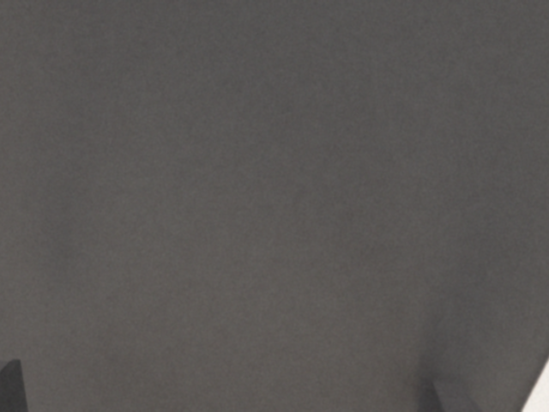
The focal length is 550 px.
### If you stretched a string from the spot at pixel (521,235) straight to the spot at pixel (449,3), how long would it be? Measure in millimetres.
41 millimeters

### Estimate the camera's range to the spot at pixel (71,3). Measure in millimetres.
106 millimeters

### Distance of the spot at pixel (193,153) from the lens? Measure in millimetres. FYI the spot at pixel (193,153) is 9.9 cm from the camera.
99 millimeters

